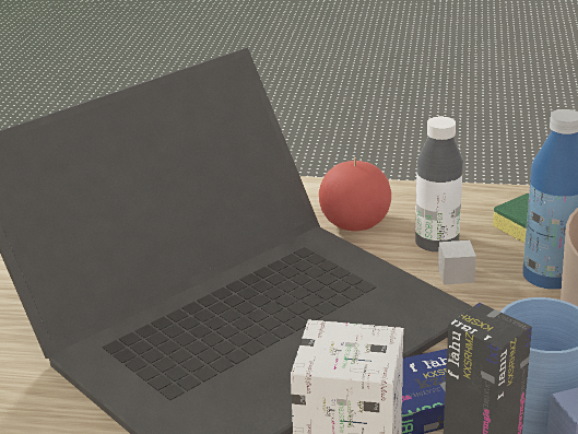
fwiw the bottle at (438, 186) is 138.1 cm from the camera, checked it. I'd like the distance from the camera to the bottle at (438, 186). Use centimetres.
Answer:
138.1 cm
